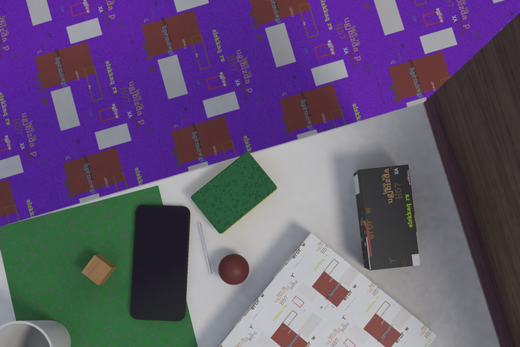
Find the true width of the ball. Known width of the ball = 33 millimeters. 33 millimeters.
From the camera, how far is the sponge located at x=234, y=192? Around 768 millimeters.
